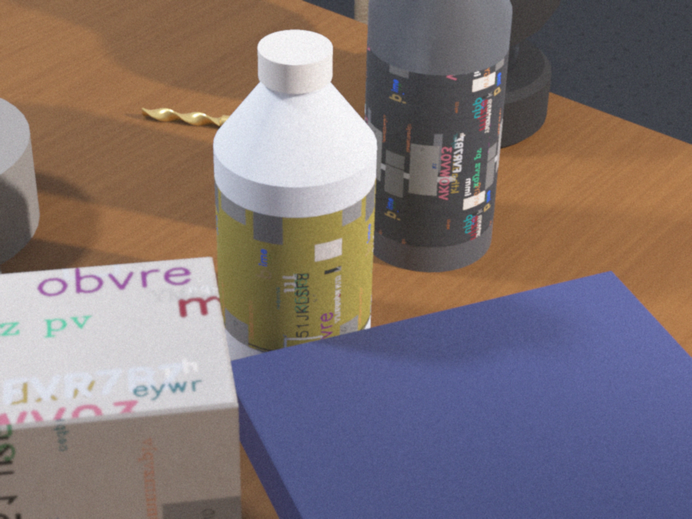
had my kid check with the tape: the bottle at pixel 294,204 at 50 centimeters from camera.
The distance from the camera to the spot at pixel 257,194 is 50.1 centimeters.
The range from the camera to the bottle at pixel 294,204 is 50 centimeters.
